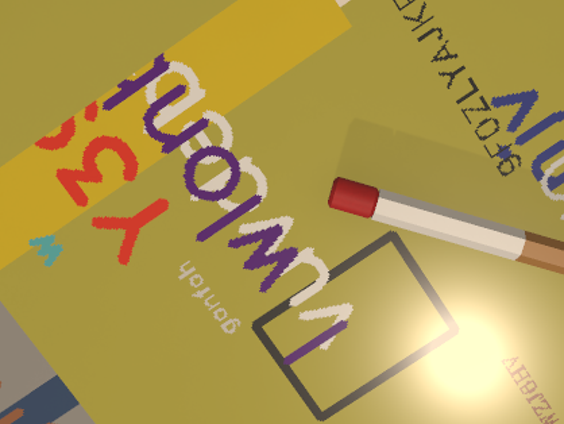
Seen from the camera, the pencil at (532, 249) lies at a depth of 0.199 metres.
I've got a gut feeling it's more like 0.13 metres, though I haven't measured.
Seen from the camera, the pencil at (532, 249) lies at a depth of 0.199 metres.
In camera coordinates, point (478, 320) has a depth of 0.211 metres.
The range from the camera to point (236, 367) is 0.217 metres.
